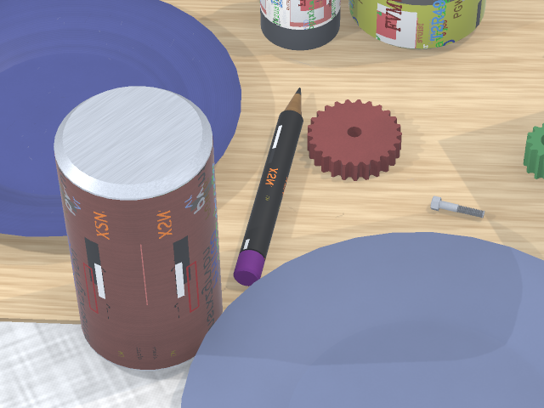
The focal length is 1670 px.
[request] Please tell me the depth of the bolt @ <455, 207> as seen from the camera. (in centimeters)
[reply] 81.9 centimetres
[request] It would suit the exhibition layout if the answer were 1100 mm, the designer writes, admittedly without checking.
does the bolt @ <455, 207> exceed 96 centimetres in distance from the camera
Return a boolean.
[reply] False
